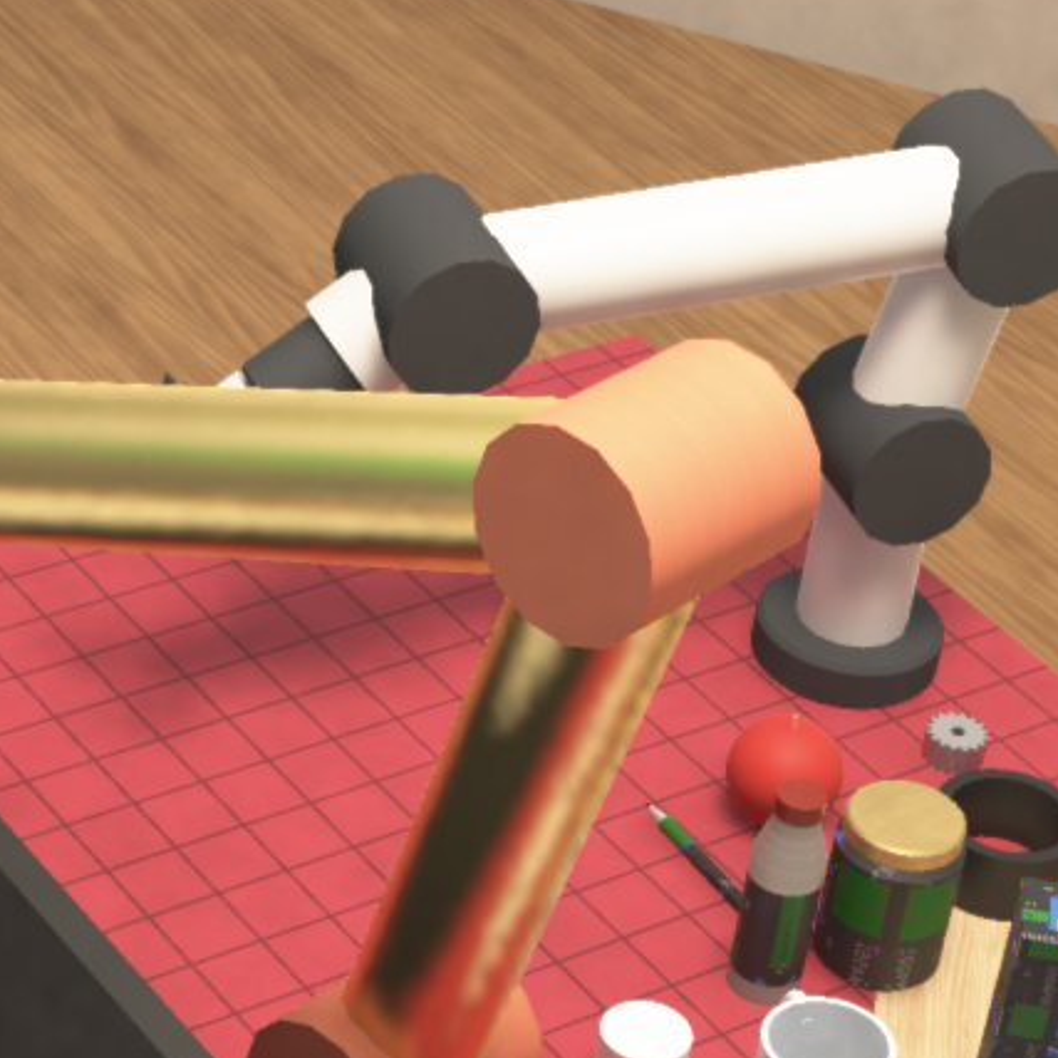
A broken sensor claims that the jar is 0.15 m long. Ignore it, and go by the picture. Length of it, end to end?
close to 0.13 m
